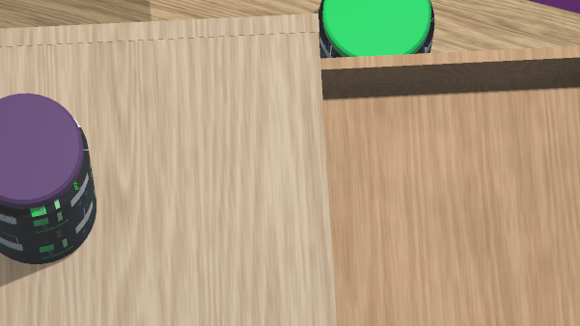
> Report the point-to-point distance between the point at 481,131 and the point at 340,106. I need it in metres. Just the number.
0.1
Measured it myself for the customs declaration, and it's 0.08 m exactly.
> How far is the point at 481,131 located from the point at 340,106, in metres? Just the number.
0.08
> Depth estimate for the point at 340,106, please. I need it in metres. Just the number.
1.78
